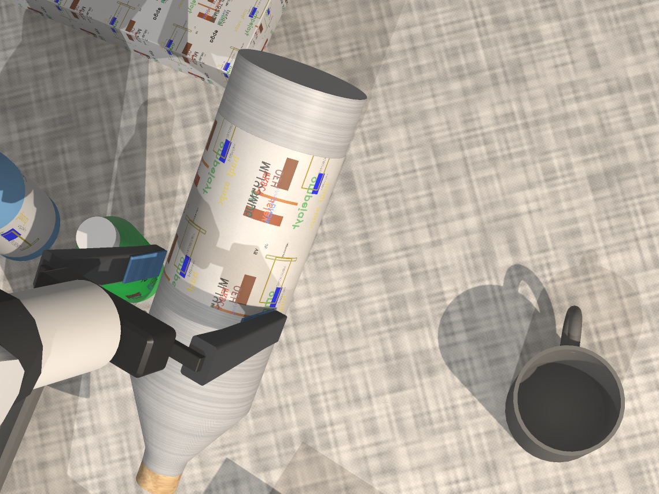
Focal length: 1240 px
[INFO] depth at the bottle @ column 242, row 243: 0.784 metres
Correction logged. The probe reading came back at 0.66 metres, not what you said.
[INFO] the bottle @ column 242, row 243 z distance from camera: 0.66 metres
